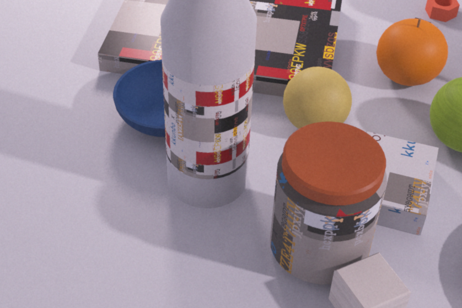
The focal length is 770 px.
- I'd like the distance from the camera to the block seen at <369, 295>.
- That's 58.7 cm.
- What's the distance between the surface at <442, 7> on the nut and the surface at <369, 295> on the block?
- ~43.6 cm
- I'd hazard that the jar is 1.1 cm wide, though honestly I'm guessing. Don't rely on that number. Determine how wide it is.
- Looks like 8.2 cm.
